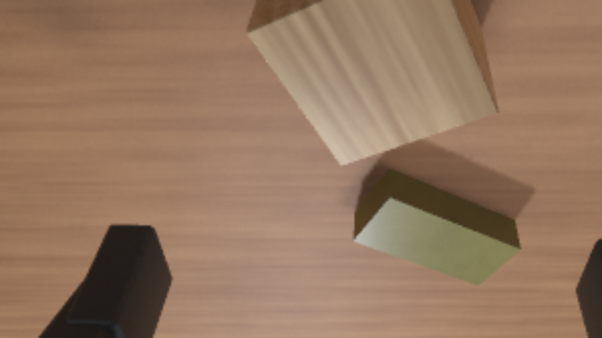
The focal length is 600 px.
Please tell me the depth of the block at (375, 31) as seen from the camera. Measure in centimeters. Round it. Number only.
12
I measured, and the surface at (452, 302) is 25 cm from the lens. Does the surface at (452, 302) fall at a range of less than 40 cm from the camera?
Yes.
